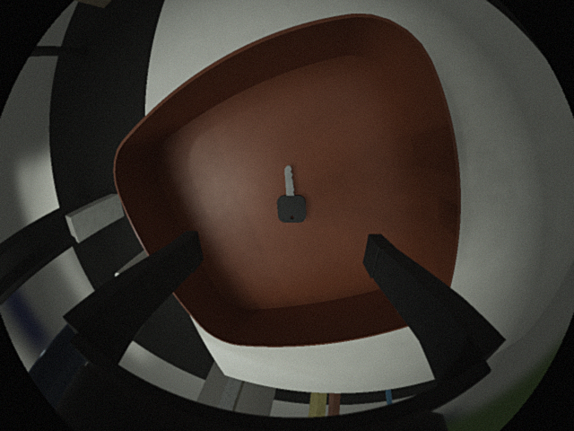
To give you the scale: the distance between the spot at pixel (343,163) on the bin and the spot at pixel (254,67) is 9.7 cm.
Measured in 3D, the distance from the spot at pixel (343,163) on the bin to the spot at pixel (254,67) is 9.7 cm.
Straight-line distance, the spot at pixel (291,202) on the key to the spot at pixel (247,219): 4.6 cm.
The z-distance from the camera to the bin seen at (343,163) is 14 cm.
